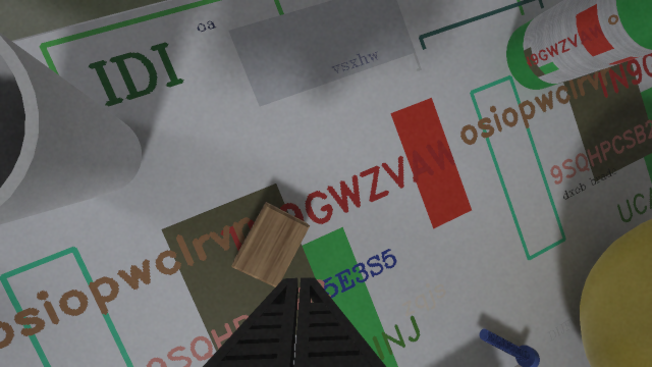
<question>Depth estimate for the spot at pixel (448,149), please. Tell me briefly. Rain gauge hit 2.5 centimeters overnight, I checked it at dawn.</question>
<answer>The camera is separated from the spot at pixel (448,149) by 22 centimeters.</answer>
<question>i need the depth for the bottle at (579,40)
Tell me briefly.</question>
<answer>Seen from the camera, the bottle at (579,40) lies at a depth of 18 centimeters.</answer>
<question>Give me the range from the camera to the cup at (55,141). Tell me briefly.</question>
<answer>Along the camera's viewing axis, the cup at (55,141) is 9 centimeters out.</answer>
